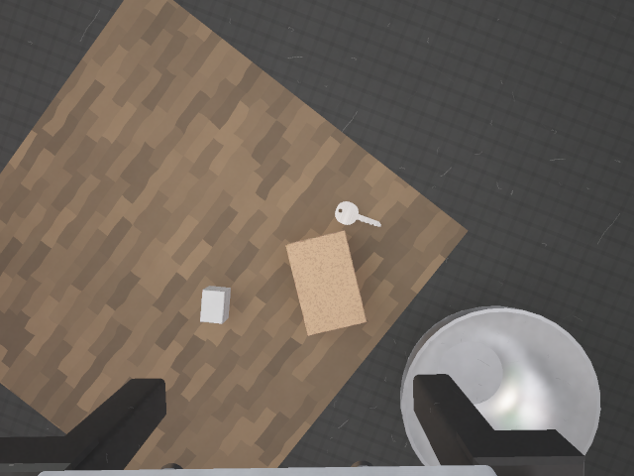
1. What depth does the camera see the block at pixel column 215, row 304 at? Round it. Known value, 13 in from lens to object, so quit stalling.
13 in from the camera.
